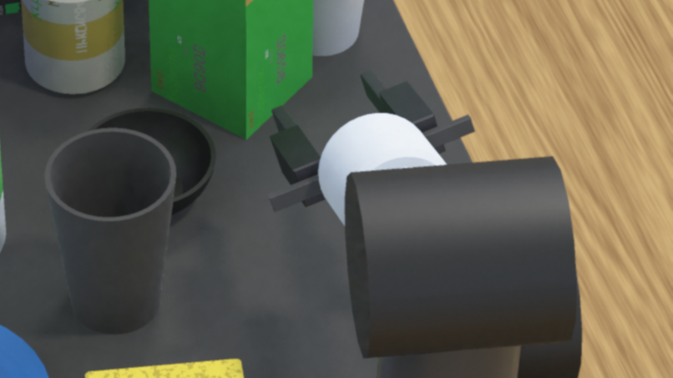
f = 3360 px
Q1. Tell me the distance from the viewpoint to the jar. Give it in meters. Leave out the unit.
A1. 2.13

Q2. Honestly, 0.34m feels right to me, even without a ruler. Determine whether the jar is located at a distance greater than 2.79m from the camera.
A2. no

